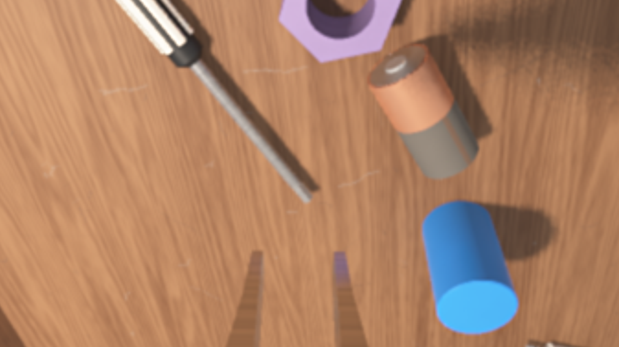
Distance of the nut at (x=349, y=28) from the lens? 22.4cm, roughly.
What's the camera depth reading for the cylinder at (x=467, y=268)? Depth: 25.1cm.
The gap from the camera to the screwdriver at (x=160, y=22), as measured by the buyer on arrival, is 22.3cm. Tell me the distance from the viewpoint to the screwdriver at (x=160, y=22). 22.3cm.
